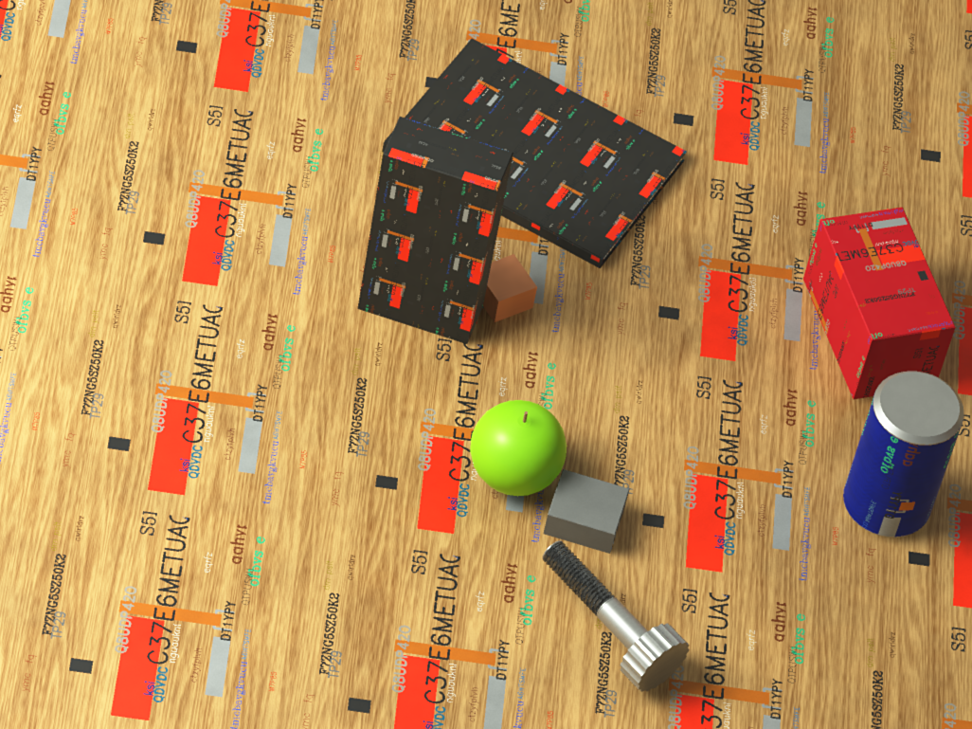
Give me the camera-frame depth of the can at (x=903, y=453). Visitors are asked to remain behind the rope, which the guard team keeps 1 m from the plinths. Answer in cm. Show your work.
True size: about 6.4 cm
Opposite edges: (860, 440), (945, 468)
Apparent size = sqrt((945 - 860)^2 + (468 - 440)^2) = 89 px
Focal length: about 4380 px
Depth = focal length * true size / apparent size = 4380 * 6.4 / 89 = 315.0 cm
